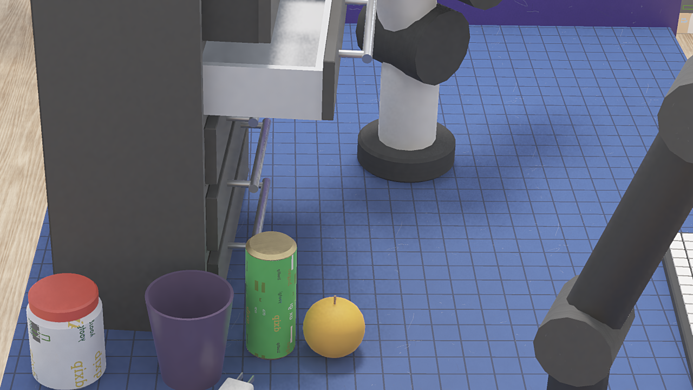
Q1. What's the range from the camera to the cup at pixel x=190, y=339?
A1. 1.5 m

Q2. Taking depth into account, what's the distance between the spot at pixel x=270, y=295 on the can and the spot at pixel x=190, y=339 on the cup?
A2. 0.1 m

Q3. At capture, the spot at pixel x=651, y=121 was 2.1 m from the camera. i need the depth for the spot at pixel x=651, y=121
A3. 2.1 m

